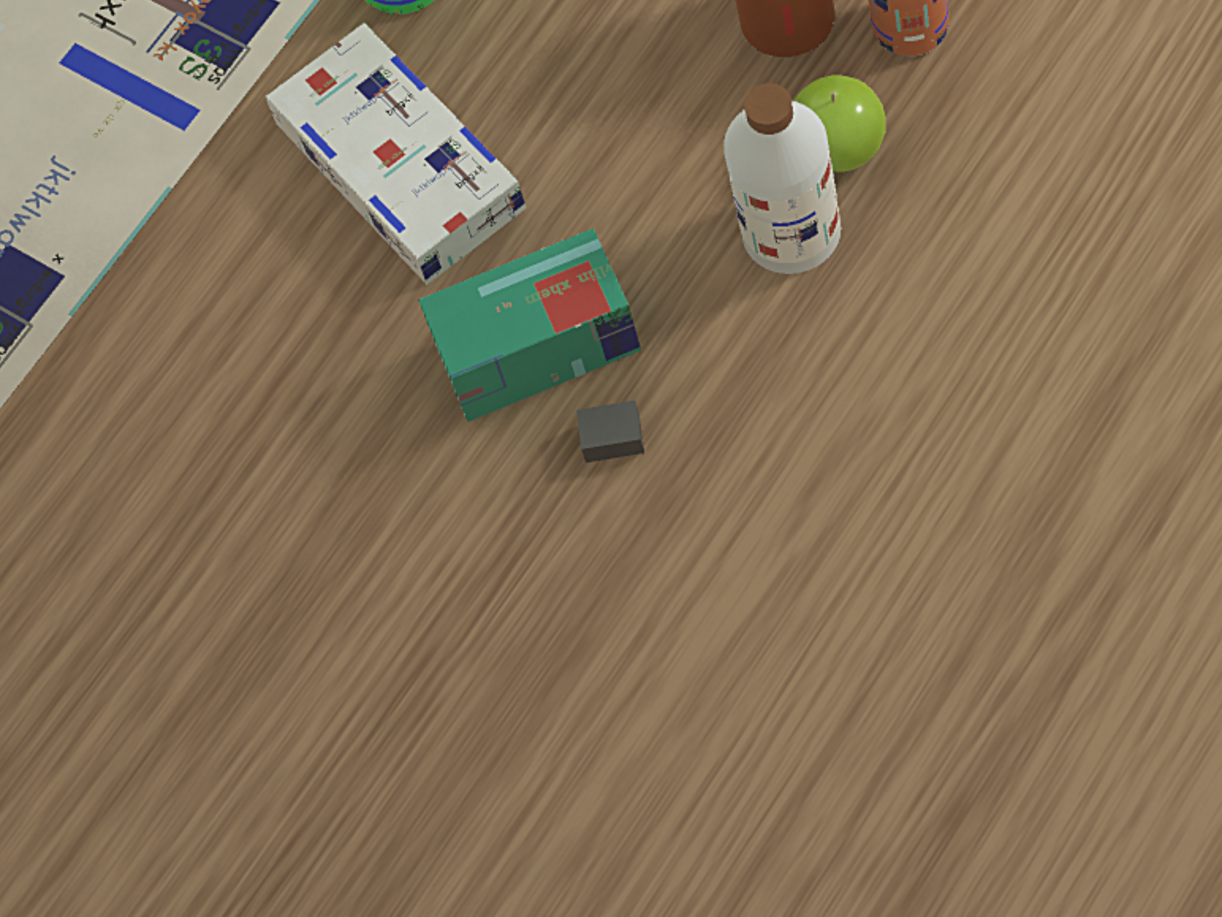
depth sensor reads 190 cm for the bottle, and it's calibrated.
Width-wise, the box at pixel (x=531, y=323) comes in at 10 cm.
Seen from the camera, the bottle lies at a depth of 190 cm.
